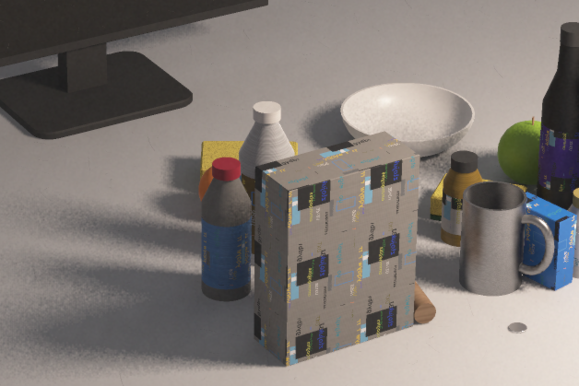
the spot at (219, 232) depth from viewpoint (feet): 8.9
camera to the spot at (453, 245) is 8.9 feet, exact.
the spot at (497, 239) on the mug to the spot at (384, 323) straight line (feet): 0.5
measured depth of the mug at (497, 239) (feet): 8.5
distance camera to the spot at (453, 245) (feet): 8.9
